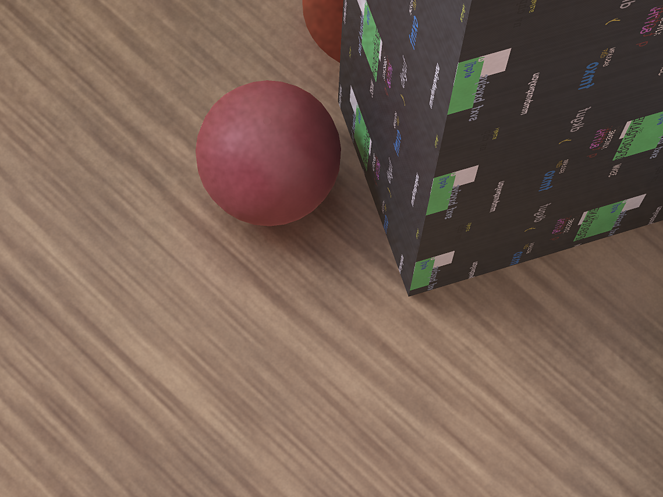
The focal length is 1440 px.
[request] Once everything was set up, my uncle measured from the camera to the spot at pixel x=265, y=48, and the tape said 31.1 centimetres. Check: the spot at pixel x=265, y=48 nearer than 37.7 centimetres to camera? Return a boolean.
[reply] true
